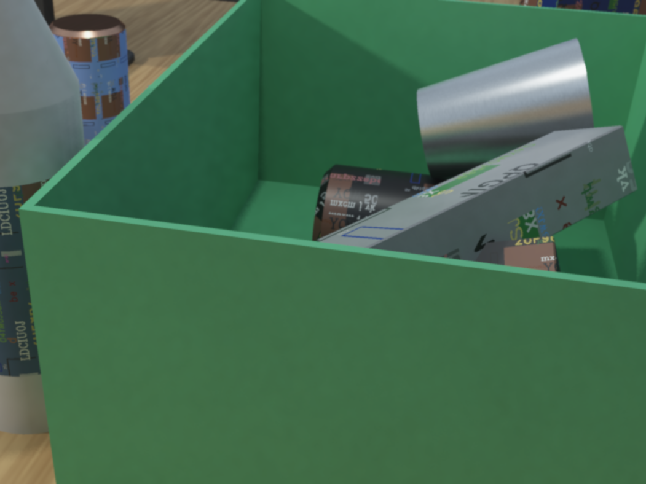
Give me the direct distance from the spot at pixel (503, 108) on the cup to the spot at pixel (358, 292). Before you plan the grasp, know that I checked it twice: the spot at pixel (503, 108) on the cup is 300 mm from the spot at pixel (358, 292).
300 mm
